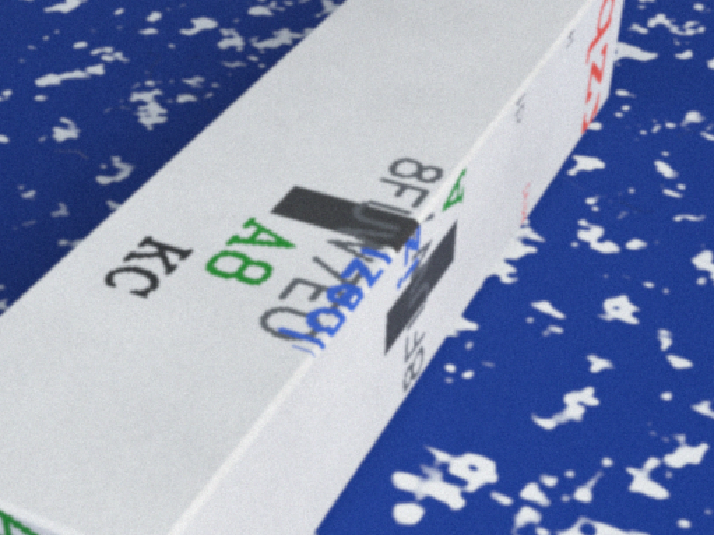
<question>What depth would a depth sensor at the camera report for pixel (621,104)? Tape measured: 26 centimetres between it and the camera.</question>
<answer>26 centimetres</answer>
